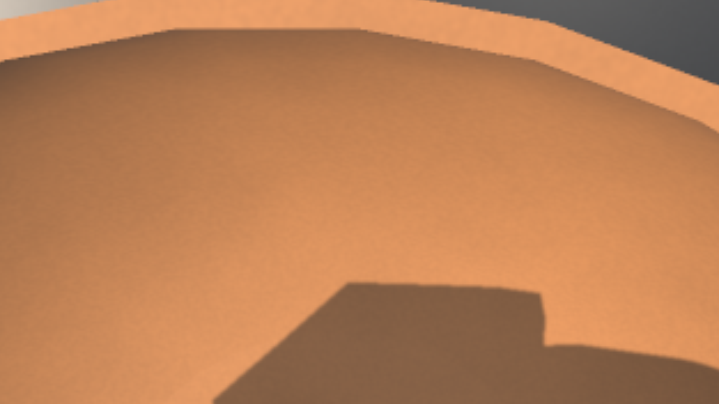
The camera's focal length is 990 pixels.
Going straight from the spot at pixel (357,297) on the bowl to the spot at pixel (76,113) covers 0.05 metres.
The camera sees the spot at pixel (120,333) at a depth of 0.13 metres.
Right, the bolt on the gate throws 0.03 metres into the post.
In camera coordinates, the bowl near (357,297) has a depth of 0.13 metres.
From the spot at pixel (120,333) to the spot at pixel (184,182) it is 0.03 metres.
